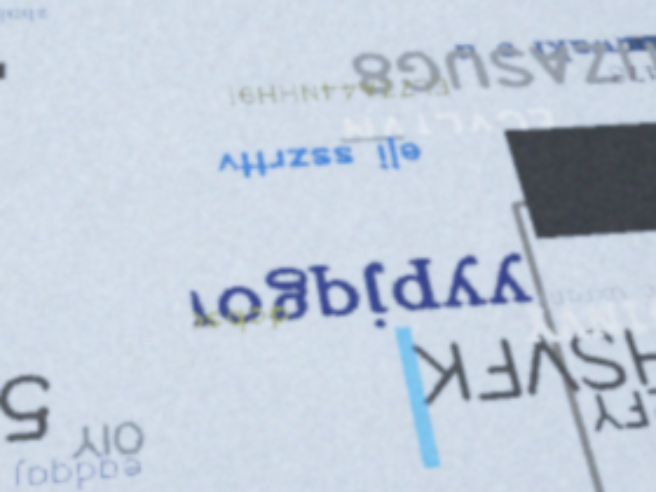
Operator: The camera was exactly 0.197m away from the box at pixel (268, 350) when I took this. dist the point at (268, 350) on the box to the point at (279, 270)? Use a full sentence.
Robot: The 3D distance between the point at (268, 350) on the box and the point at (279, 270) comes to 0.015m.
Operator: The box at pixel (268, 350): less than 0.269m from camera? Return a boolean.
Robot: true
